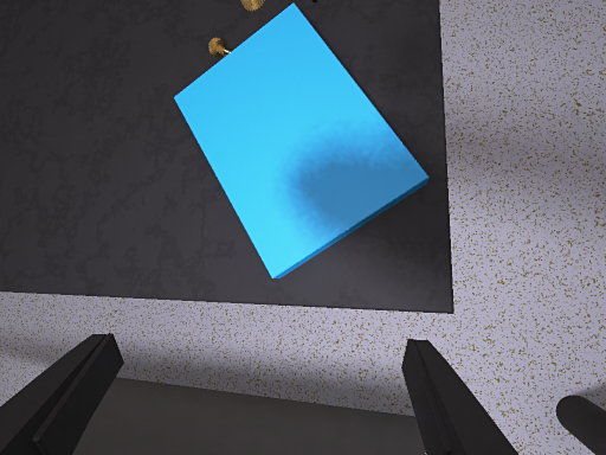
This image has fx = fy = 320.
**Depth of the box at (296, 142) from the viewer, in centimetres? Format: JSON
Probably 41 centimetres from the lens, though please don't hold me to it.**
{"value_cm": 31}

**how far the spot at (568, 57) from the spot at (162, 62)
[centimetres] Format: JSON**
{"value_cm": 110}

